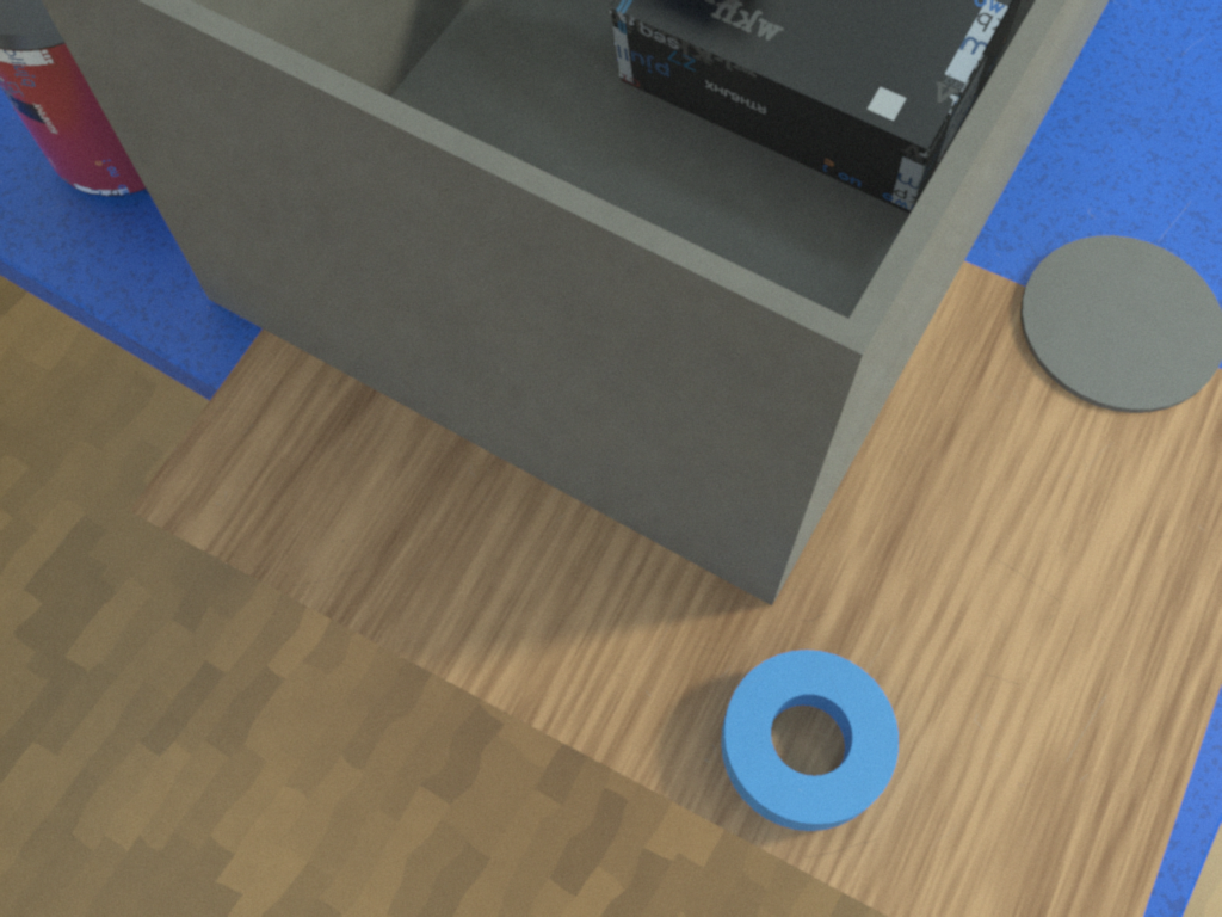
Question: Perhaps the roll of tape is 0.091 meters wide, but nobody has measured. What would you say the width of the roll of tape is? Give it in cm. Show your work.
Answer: Distance ~ 49.9 cm
Edges: (745, 677), (871, 802)
Size in pixels = sqrt((871 - 745)**2 + (802 - 677)**2) = 177 px
Focal length ~ 1280 px
Actual size = distance * size in pixels / focal length = 49.9 * 177 / 1280 = 6.9 cm
